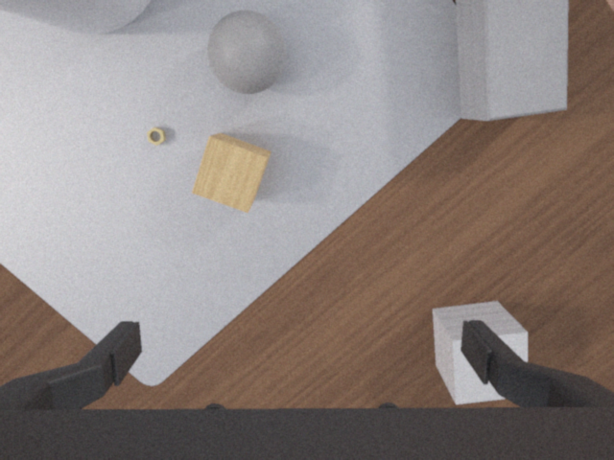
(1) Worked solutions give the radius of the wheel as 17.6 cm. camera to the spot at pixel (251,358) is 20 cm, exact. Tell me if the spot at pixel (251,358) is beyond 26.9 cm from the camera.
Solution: No
